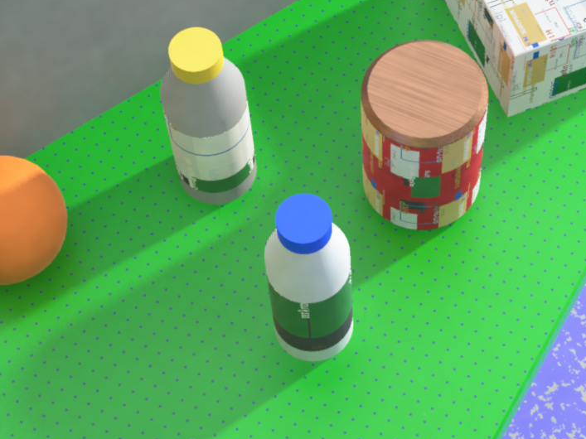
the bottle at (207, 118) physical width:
2 in
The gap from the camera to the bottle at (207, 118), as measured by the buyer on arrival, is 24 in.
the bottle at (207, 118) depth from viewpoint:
24 in
